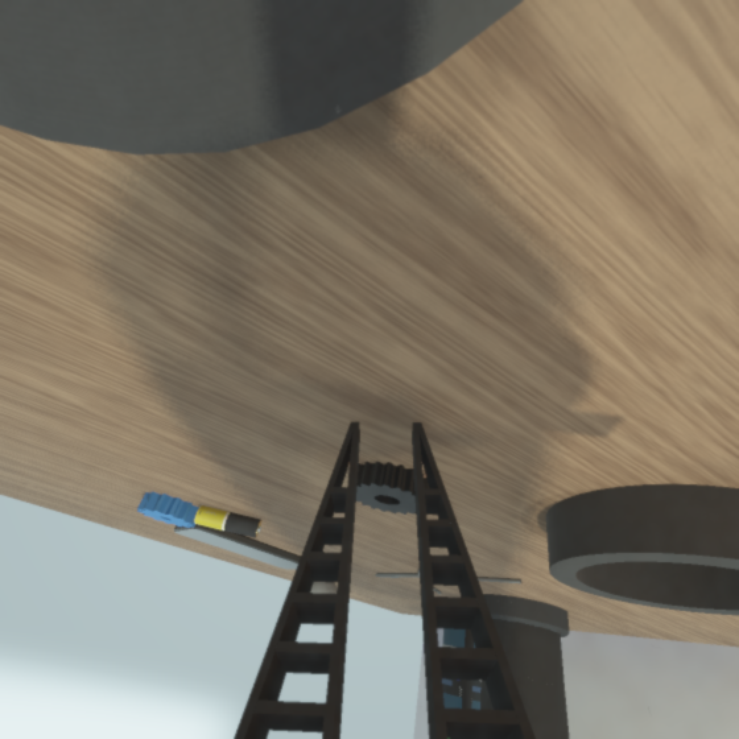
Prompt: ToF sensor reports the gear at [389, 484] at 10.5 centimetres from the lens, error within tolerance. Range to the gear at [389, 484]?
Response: 10.5 centimetres

